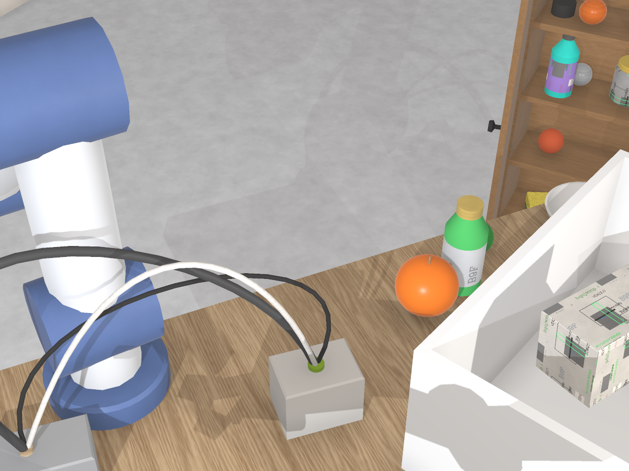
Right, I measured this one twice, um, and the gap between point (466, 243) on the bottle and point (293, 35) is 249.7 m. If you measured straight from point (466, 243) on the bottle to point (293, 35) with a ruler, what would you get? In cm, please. 249.7 m can't be right. It looks like about 249.7 cm.
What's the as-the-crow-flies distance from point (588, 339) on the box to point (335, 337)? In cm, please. 31.9 cm
